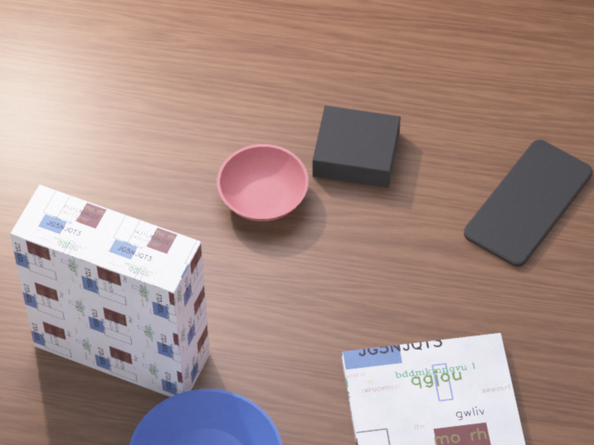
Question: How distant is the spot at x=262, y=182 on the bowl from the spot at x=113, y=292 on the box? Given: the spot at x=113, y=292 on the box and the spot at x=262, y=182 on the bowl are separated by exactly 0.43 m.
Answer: Going straight from the spot at x=113, y=292 on the box to the spot at x=262, y=182 on the bowl covers 0.43 m.

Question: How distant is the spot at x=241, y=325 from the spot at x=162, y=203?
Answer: The vector from the spot at x=162, y=203 to the spot at x=241, y=325 has a length of 0.23 m.

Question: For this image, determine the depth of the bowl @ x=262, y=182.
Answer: The camera depth at the bowl @ x=262, y=182 is 2.92 m.

